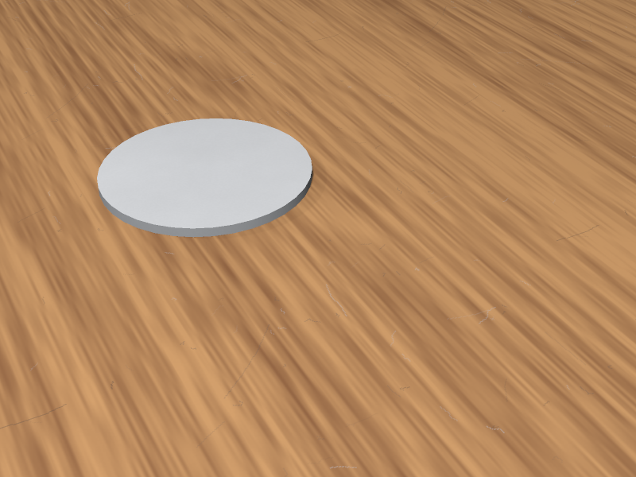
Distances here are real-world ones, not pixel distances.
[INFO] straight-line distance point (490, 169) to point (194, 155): 13 cm
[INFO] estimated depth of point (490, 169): 42 cm
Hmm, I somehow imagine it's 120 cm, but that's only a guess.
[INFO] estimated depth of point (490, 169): 42 cm
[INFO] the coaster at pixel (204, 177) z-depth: 41 cm
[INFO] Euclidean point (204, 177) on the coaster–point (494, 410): 17 cm
